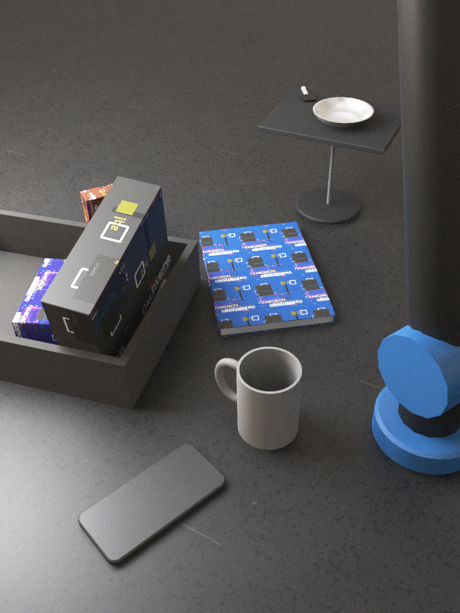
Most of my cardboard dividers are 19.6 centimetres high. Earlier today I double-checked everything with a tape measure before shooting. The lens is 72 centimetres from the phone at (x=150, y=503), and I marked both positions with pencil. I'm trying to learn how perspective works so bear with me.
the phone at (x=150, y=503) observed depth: 72 centimetres.
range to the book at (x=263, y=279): 99.6 centimetres.
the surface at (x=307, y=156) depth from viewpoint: 130.8 centimetres.
